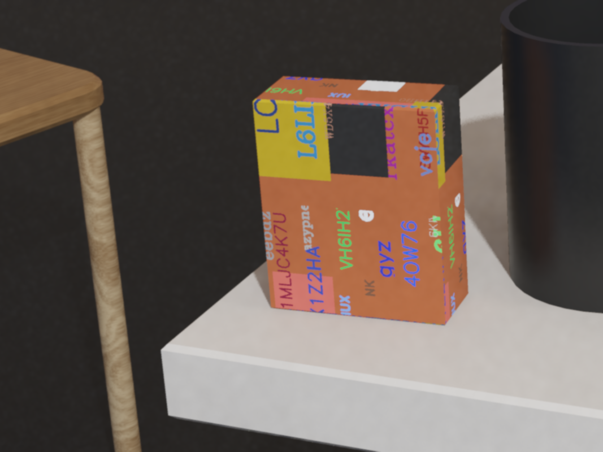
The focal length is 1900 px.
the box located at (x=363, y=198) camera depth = 26 inches
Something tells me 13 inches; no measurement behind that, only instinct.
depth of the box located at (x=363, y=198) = 26 inches
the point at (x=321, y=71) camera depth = 132 inches
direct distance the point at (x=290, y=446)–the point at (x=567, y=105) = 59 inches
